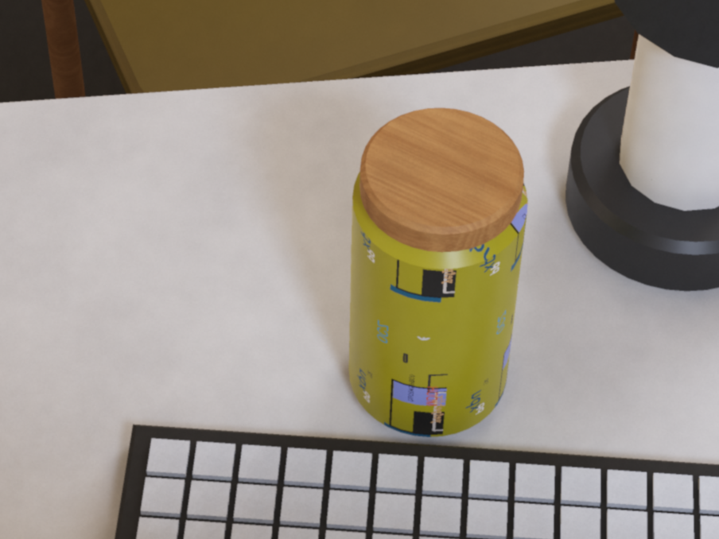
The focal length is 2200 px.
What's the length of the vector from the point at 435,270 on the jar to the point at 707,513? Approximately 0.164 m.
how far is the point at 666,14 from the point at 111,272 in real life Approximately 0.283 m.
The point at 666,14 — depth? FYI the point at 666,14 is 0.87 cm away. That 0.87 cm doesn't fit this picture. I'd estimate 0.866 m.
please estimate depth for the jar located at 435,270 Approximately 0.841 m.
